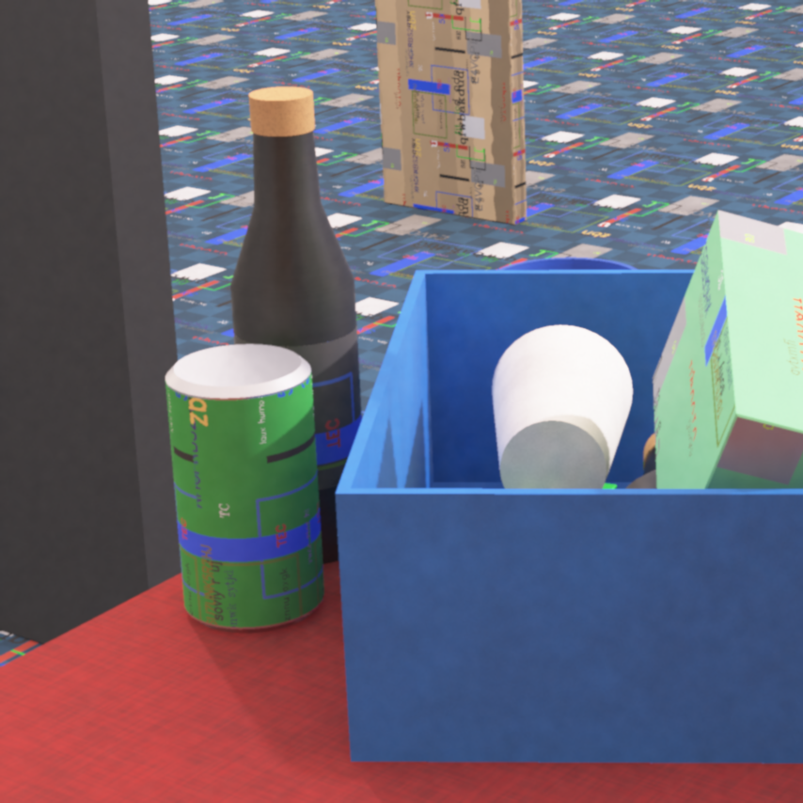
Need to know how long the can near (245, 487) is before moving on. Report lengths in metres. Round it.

~0.13 m

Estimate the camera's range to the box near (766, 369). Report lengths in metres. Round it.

~0.91 m

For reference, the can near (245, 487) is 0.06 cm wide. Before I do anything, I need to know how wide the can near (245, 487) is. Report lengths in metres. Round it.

That 0.06 cm doesn't fit this picture. I'd estimate 0.06 m.

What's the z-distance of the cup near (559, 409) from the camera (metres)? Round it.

~1.06 m

